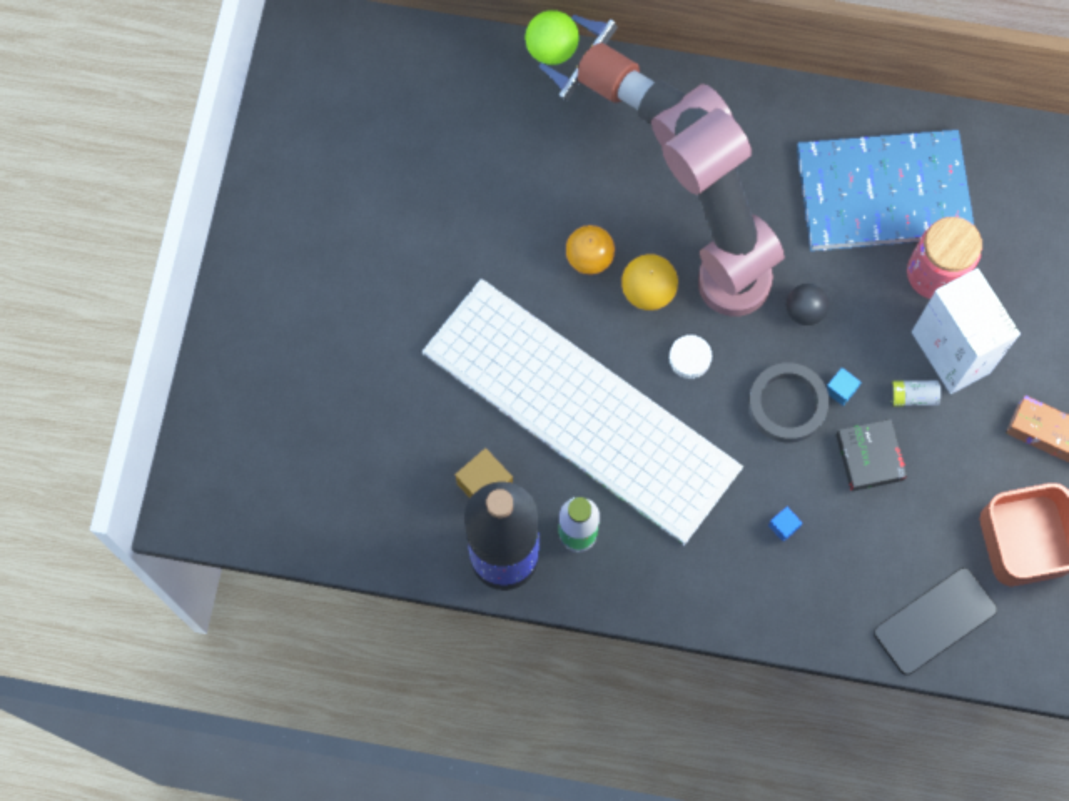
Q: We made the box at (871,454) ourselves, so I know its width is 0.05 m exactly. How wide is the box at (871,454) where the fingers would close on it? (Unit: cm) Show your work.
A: Physical size = 5.0 cm (your figure)
So the width is 5.0 cm.
